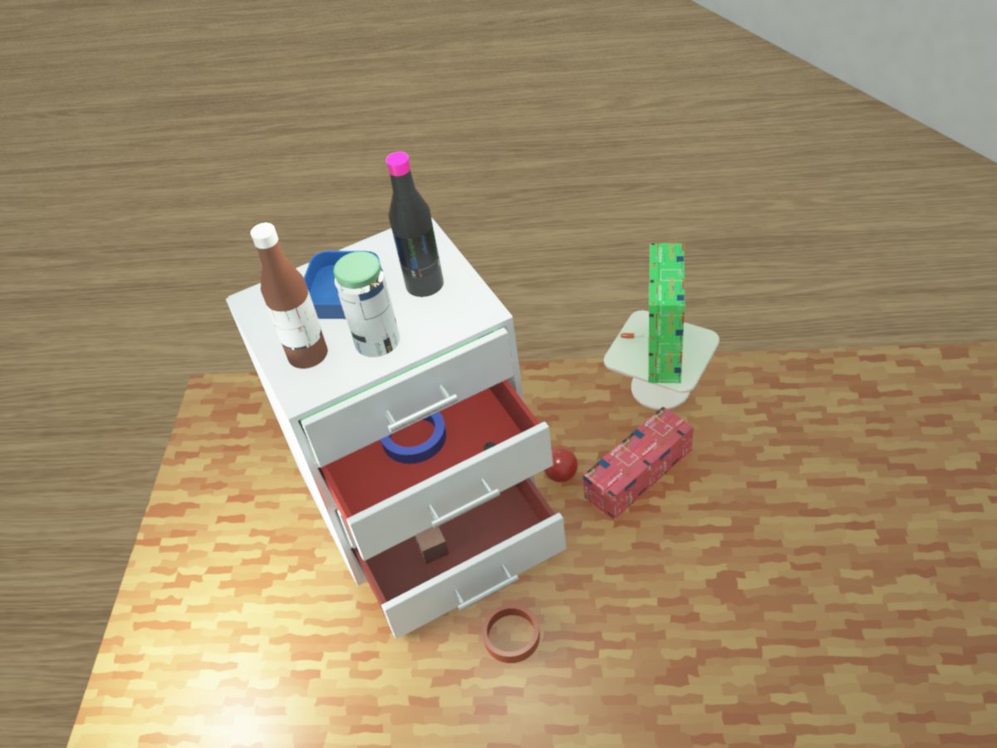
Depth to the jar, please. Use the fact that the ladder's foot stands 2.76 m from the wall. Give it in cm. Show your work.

Actual size ≈ 15.5 cm
Opposite edges: (351, 253), (383, 355)
Size in pixels = sqrt((383 - 351)^2 + (355 - 253)^2) = 107 px
Focal length ≈ 980 px
Depth = focal length * actual size / size in pixels = 980 * 15.5 / 107 = 142.0 cm
